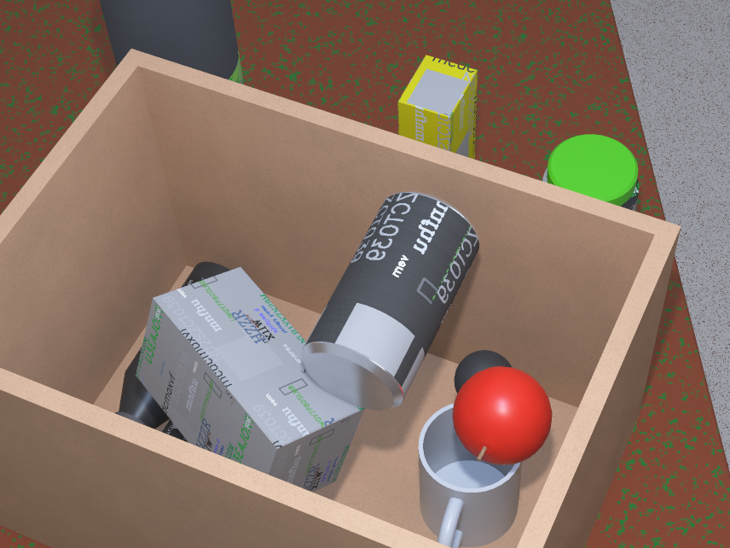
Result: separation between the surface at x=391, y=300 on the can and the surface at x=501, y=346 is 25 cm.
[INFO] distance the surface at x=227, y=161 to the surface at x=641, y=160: 44.8 cm
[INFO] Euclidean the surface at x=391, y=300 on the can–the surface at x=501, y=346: 25 cm
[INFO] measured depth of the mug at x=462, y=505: 107.8 cm
